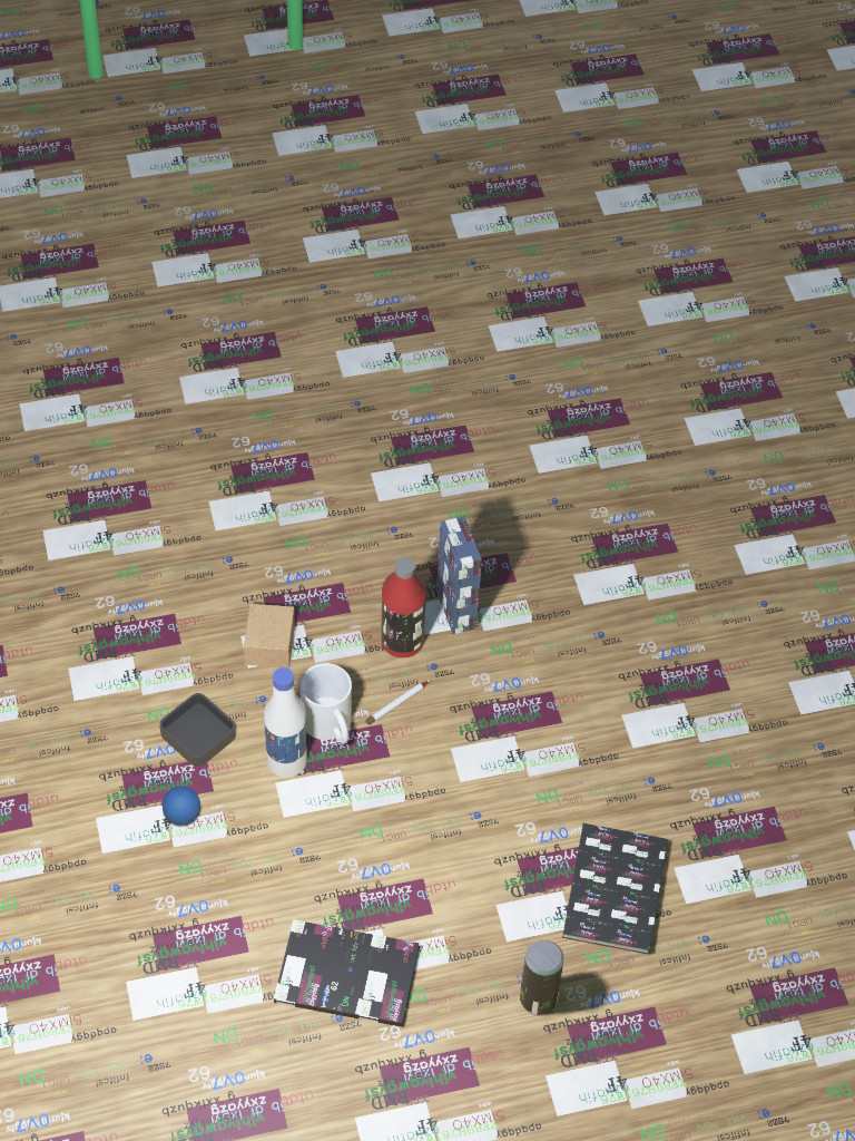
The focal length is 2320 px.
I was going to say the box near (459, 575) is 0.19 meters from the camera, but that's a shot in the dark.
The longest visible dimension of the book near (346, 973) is 0.18 meters.
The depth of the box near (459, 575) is 3.49 meters.
